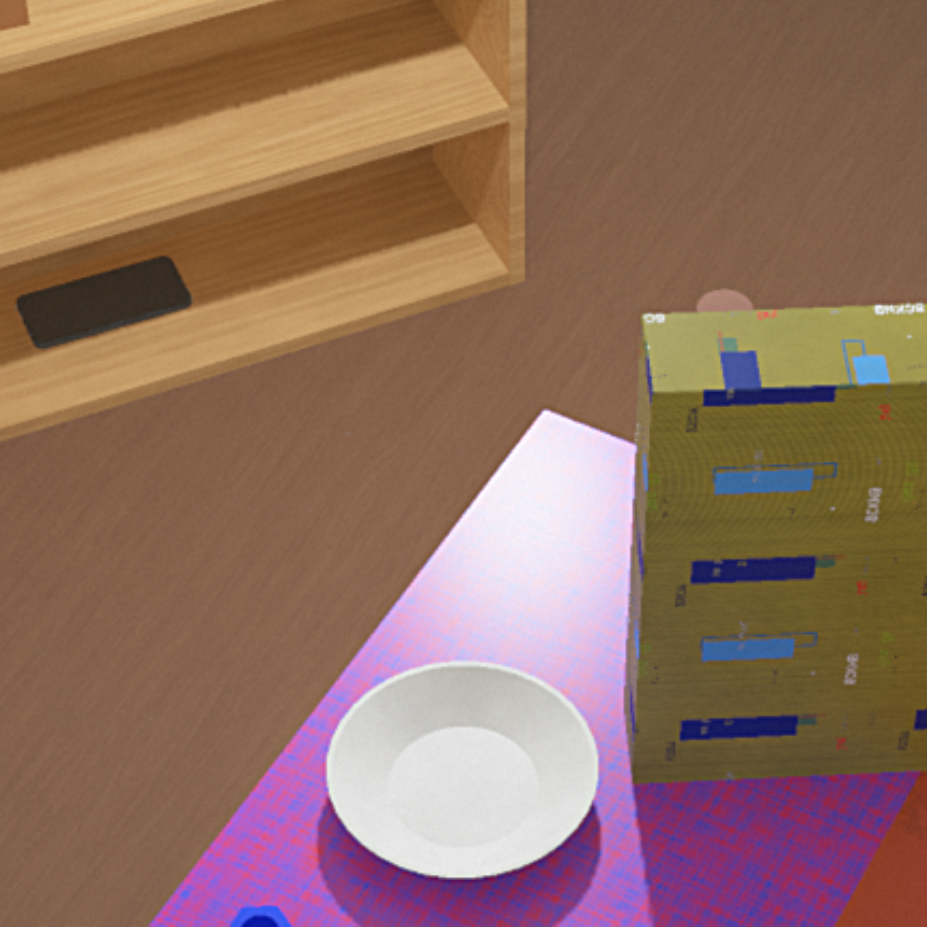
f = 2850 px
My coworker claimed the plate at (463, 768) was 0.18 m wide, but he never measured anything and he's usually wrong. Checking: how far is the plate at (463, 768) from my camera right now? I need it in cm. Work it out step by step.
Actual size ≈ 14.8 cm
Opposite edges: (327, 769), (596, 769)
Size in pixels = 596 − 327 = 269 px
Distance = focal length × actual size / size in pixels = 2850 × 14.8 / 269 = 156.8 cm
